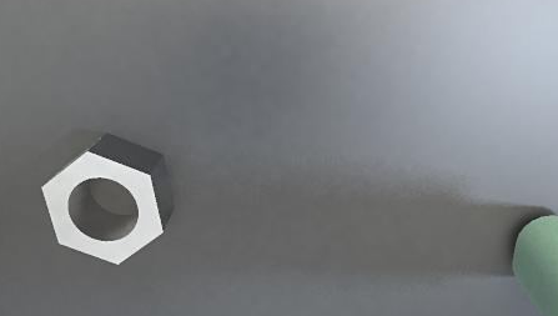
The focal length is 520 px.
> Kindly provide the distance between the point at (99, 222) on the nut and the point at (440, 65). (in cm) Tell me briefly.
Straight line: 6.9 centimeters.
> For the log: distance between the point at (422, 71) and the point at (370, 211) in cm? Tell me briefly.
2.9 centimeters
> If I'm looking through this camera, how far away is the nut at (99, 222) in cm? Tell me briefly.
Approximately 9.9 centimeters.
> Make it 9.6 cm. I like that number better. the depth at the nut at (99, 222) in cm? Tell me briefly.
Approximately 9.9 centimeters.
